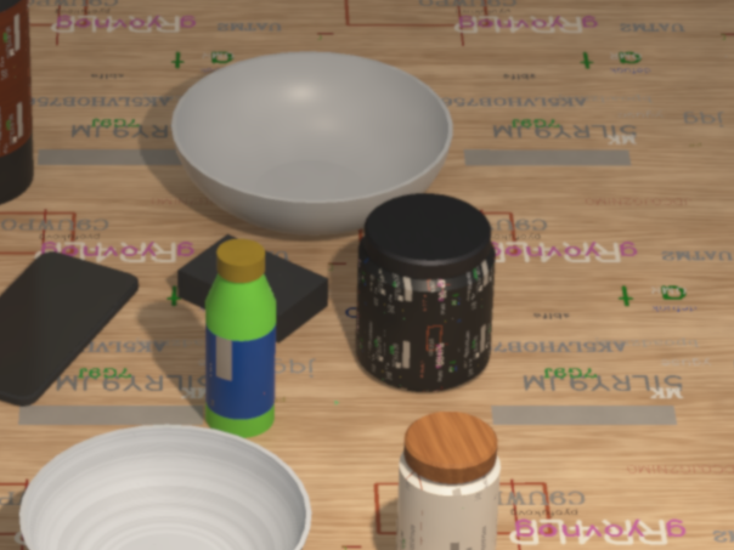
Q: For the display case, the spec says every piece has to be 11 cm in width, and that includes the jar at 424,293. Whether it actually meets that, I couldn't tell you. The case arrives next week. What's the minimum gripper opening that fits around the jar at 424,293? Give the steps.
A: Depth ~ 233.8 cm
Edges: (358, 290), (492, 294)
Span in the image = sqrt((492 - 358)**2 + (294 - 290)**2) = 134 px
Focal length ~ 3640 px
Physical span = depth * span in the image / focal length = 233.8 * 134 / 3640 = 8.6 cm
